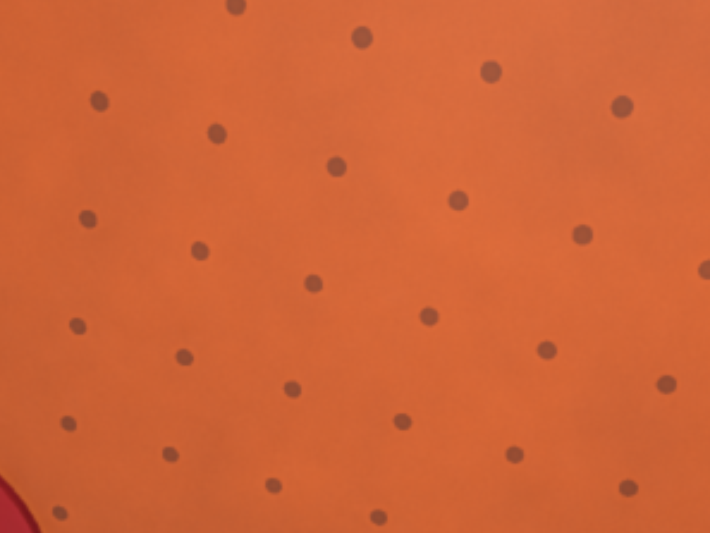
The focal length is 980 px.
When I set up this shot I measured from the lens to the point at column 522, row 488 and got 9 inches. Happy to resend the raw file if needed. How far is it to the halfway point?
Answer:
4.5 inches
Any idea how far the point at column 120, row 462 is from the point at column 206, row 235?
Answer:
~2.7 inches
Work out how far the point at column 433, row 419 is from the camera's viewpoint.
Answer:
~9 inches
